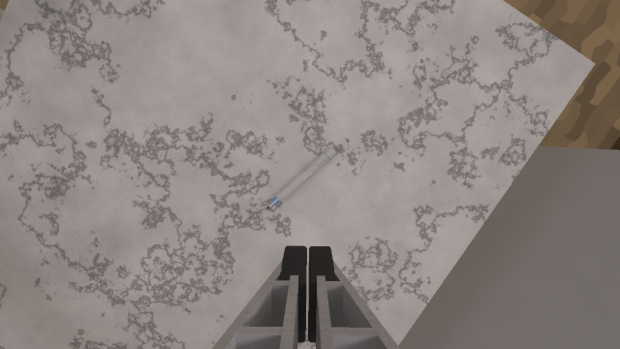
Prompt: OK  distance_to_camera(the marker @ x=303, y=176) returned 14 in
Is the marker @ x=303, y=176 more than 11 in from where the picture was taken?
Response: yes

